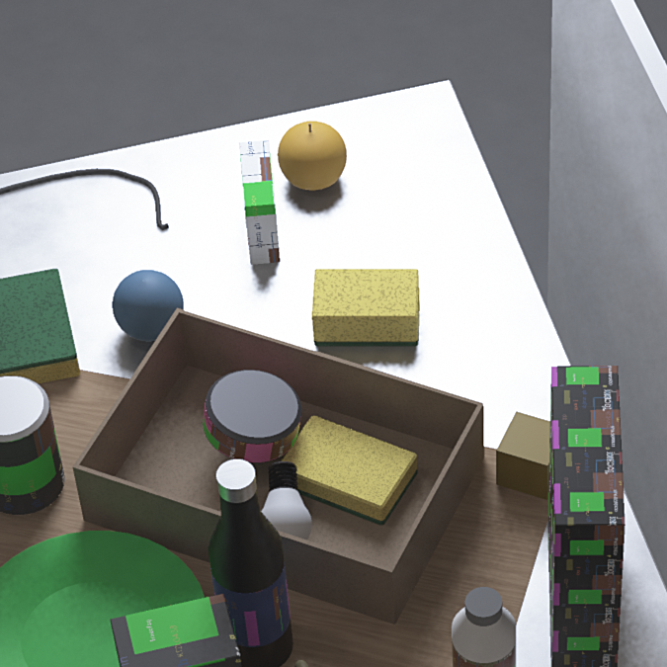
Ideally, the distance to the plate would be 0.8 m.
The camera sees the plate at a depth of 2.2 m.
